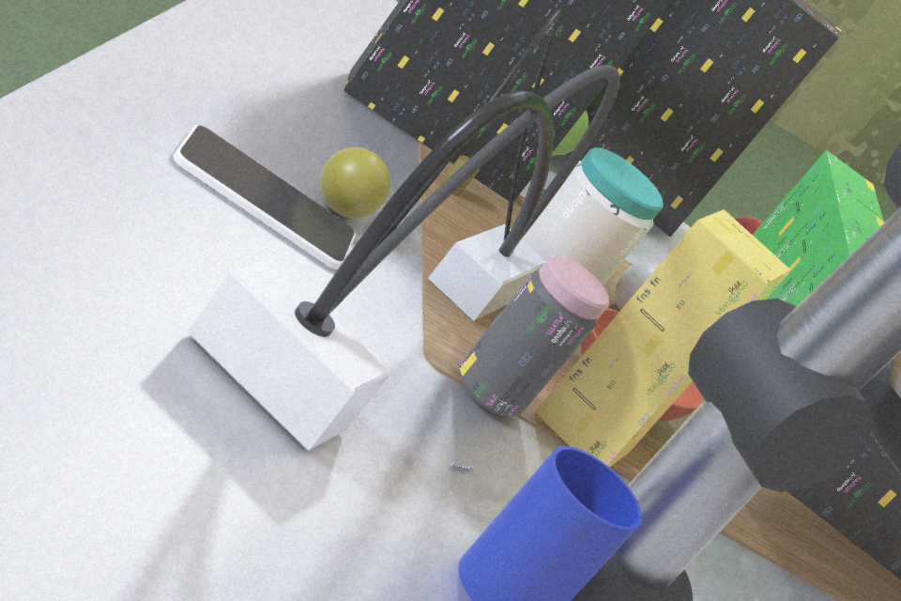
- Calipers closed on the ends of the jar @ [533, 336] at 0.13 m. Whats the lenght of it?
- 0.13 m
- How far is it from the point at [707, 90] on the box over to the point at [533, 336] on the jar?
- 0.65 m
